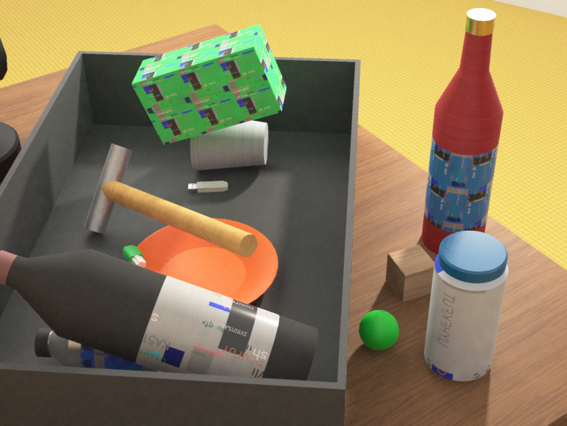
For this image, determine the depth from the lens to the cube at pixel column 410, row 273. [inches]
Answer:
39.8 inches
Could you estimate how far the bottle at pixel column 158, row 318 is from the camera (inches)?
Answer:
32.6 inches
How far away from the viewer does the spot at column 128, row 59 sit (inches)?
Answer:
50.2 inches
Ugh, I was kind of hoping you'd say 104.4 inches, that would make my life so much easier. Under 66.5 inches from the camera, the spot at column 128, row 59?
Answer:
yep
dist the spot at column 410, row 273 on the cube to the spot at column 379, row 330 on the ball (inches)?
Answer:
3.7 inches
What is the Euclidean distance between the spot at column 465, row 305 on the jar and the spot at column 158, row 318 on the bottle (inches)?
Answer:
11.6 inches
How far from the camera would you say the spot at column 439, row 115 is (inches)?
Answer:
39.4 inches
